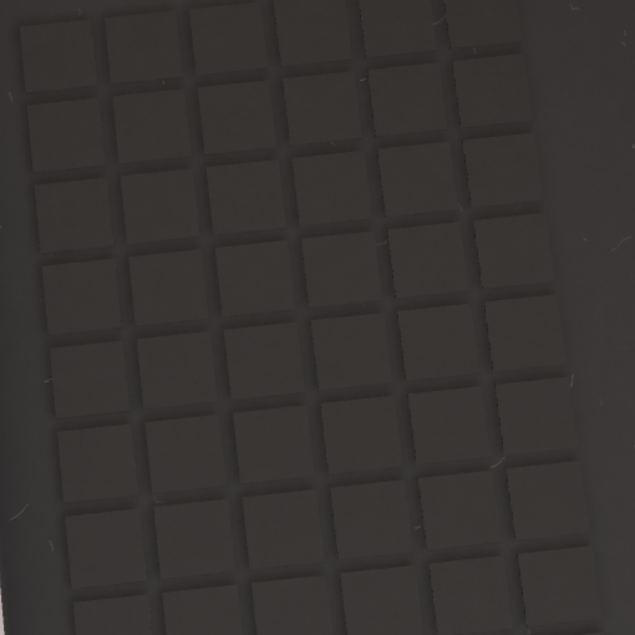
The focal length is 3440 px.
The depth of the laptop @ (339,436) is 73.9 cm.
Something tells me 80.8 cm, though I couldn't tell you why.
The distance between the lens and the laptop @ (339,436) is 73.9 cm.
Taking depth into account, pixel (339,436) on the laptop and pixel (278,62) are 8.8 cm apart.
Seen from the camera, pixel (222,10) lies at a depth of 77.1 cm.
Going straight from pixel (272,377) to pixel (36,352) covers 5.1 cm.
